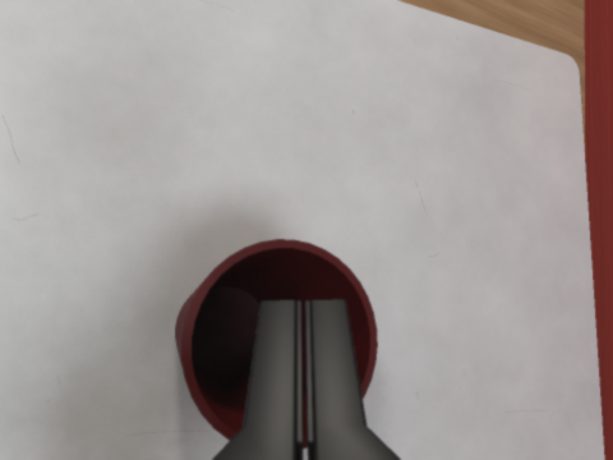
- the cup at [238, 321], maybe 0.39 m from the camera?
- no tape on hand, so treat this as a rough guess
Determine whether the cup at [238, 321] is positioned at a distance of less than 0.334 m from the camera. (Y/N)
Y

